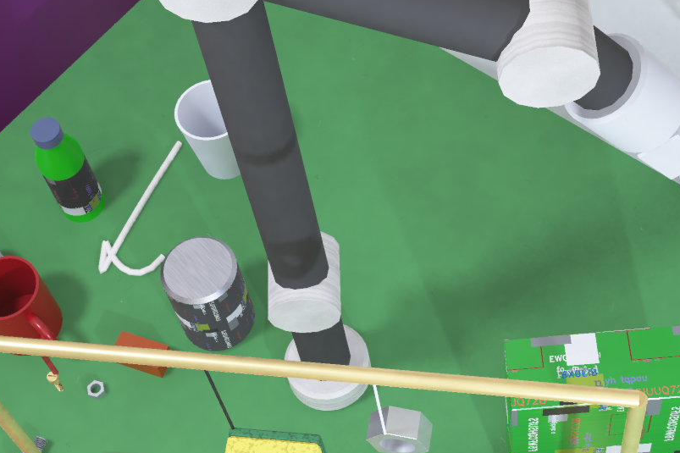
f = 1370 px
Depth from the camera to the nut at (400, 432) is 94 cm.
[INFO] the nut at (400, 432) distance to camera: 94 cm
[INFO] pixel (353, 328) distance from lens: 137.6 cm
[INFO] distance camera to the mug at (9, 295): 142.3 cm
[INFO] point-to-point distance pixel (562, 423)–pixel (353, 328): 31.3 cm
